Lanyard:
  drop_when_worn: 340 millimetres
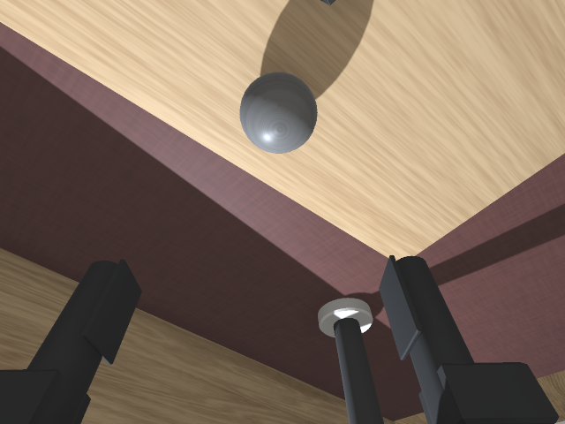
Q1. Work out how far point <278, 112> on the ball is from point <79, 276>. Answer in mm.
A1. 396 millimetres

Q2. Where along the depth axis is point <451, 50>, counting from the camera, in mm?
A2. 261 millimetres

